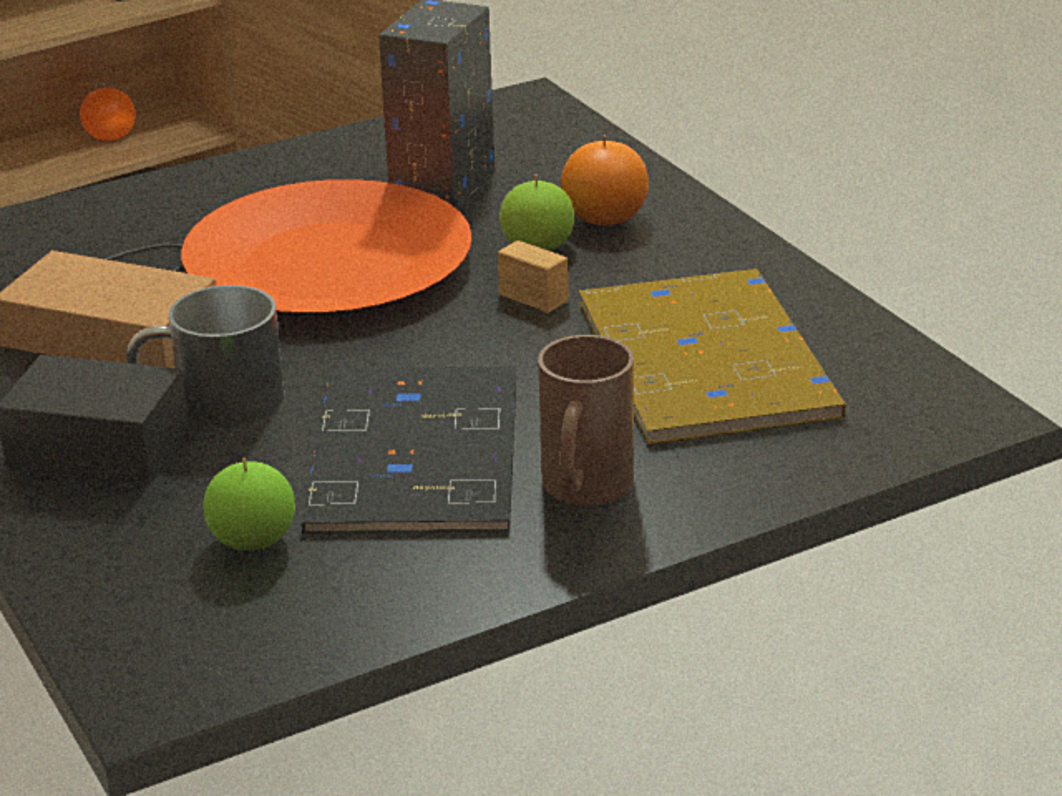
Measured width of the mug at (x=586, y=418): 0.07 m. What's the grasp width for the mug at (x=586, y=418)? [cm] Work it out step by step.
Physical span = 7.0 cm (as stated)
So the width is 7.0 cm.
